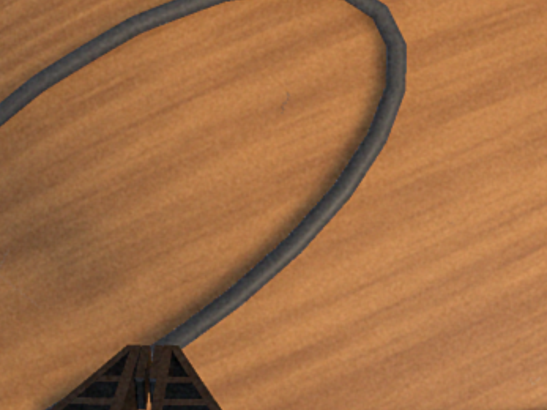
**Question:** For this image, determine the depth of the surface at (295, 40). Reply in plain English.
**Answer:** Its depth is about 6.1 inches.

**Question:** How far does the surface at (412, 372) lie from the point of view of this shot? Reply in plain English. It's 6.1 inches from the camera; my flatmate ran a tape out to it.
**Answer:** The camera is 6.1 inches from the surface at (412, 372).

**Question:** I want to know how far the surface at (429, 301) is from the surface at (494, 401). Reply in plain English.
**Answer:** I get 1.5 inches.

